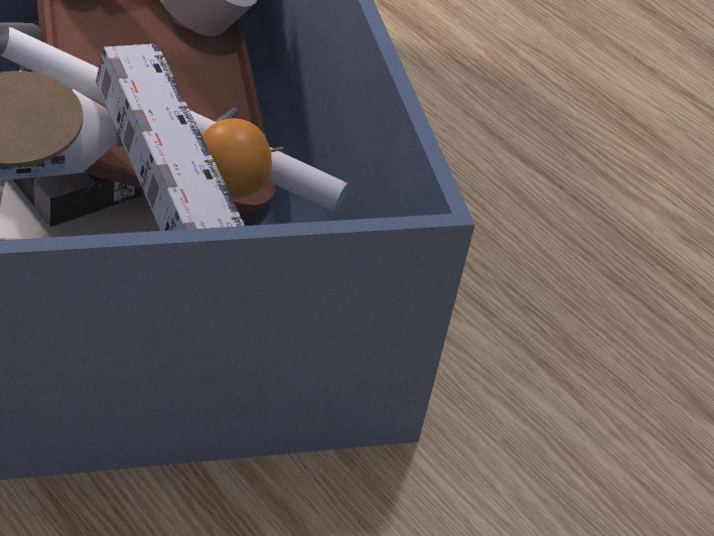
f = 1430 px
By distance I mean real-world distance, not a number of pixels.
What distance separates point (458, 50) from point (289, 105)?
21.9 centimeters
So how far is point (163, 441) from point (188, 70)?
42.5 centimeters
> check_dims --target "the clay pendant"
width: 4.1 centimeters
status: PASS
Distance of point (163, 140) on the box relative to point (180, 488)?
25.6 centimeters
